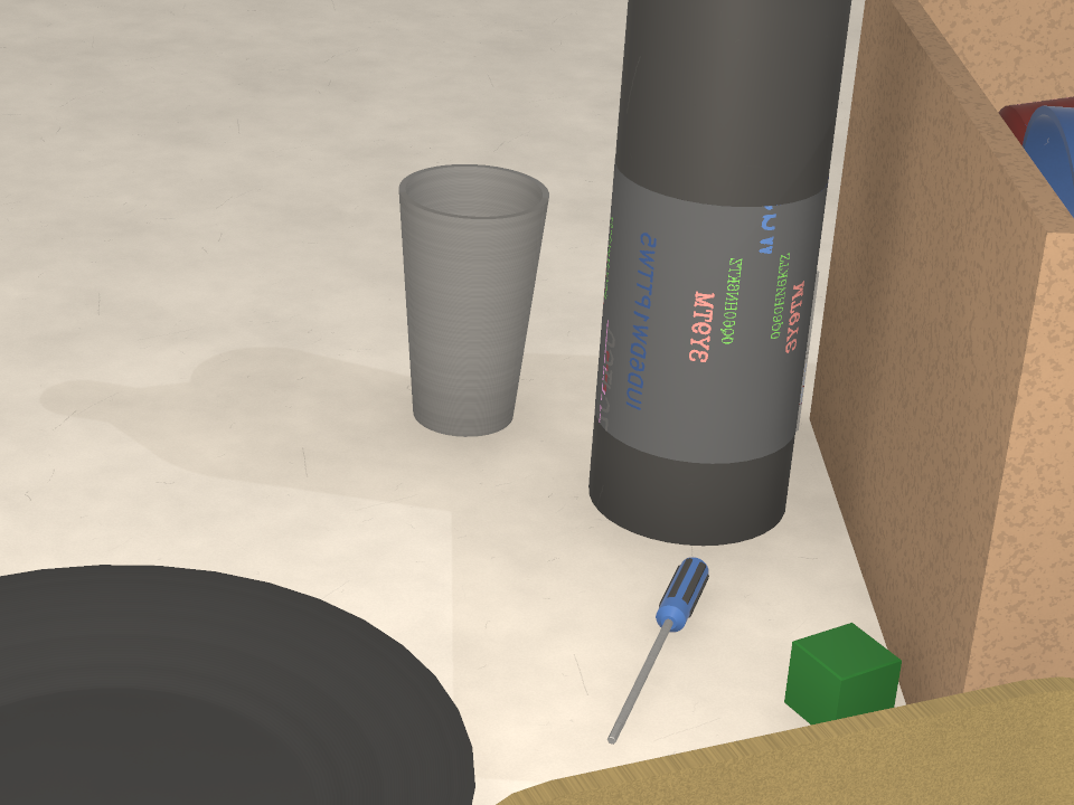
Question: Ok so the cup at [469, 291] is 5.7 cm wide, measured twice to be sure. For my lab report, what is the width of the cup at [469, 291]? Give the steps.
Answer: True size: about 5.7 cm (from the question)
There's nothing to calculate: the width is 5.7 cm.
